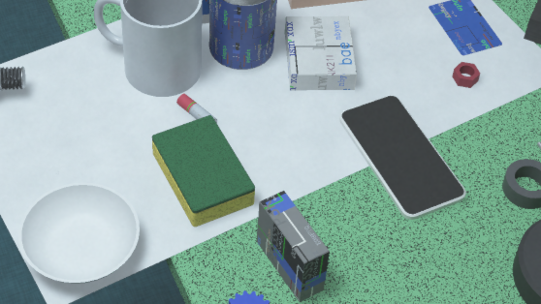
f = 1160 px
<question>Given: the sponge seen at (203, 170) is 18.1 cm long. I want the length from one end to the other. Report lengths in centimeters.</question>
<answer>From what you told me, 18.1 cm.</answer>
